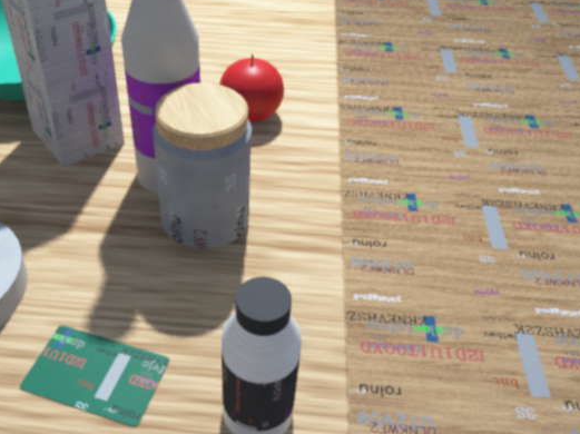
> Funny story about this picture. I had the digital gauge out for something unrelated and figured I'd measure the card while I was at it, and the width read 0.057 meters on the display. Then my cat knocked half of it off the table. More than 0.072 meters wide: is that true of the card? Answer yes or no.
no
